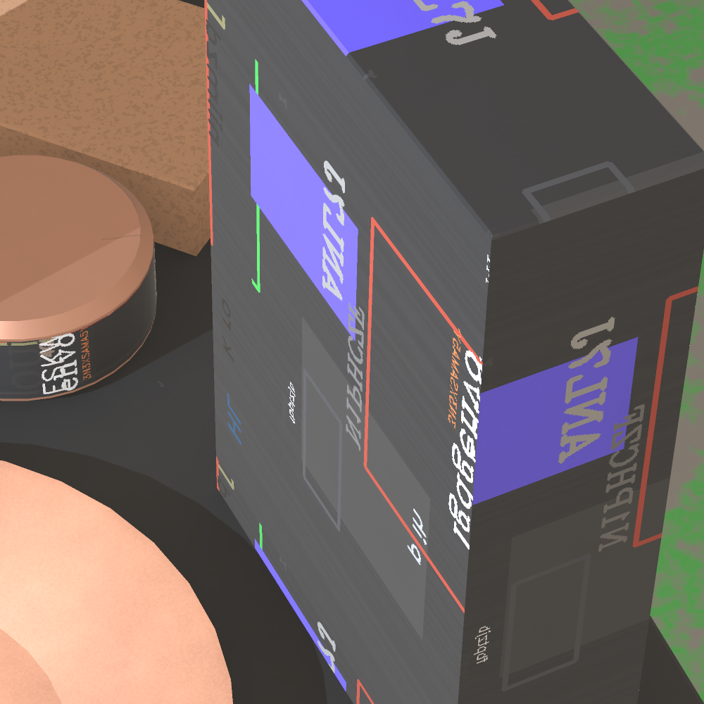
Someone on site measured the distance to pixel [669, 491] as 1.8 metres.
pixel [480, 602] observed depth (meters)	0.663
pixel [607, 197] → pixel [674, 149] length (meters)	0.022
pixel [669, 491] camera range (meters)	1.8
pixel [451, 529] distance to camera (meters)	0.653
